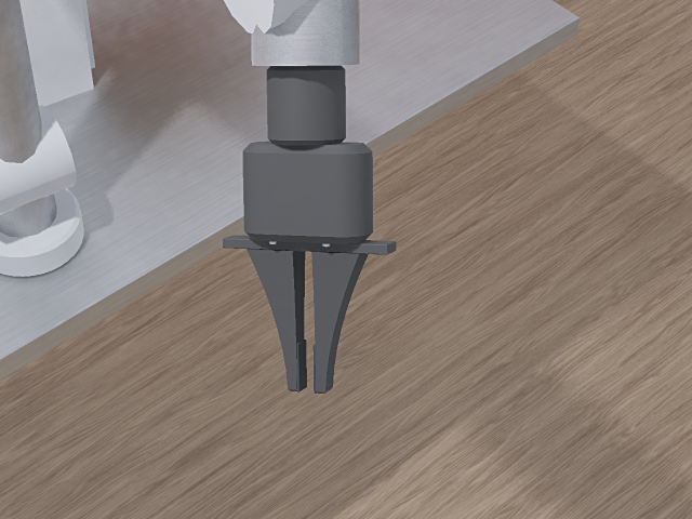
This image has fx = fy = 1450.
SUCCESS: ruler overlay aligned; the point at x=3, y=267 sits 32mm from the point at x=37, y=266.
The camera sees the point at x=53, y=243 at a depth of 1384mm.
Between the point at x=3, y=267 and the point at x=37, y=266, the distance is 32mm.
